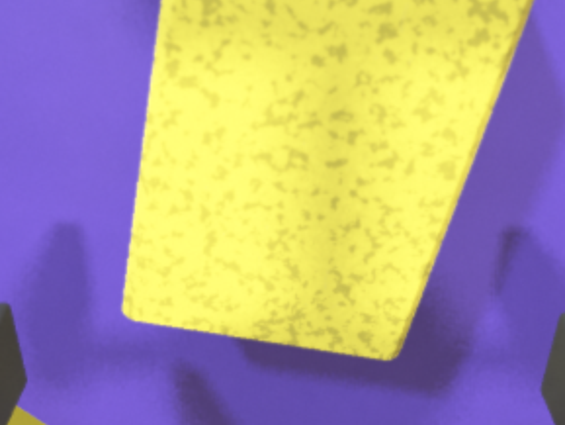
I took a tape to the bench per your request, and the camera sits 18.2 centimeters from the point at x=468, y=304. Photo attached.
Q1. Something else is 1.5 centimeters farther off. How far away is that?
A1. 19.7 centimeters

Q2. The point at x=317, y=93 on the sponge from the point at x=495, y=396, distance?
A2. 12.6 centimeters

